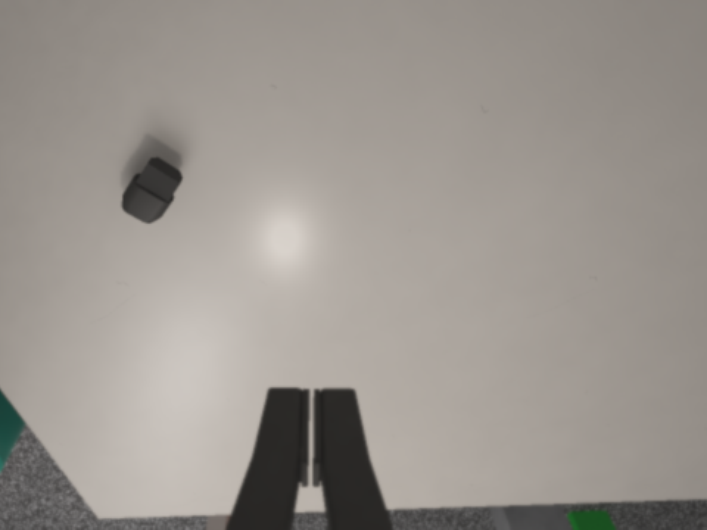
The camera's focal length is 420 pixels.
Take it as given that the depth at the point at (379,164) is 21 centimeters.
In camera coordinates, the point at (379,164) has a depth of 21 centimeters.
